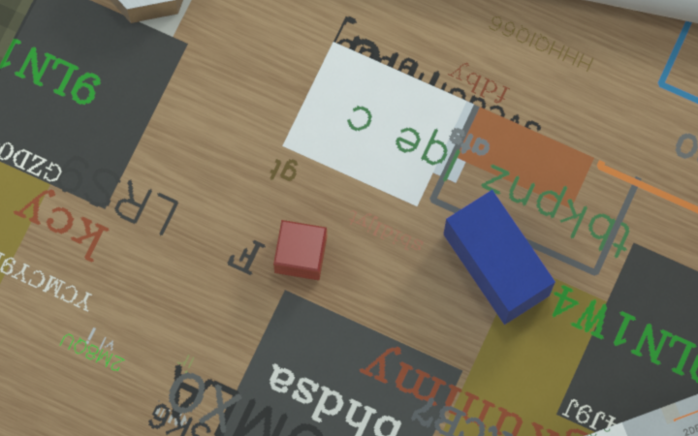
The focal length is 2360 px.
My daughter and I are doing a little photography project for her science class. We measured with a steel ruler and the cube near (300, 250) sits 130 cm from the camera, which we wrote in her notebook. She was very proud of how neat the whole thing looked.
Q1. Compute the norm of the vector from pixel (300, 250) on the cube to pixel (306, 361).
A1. It comes to 6.3 cm.

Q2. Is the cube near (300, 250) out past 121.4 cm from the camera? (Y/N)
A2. Y

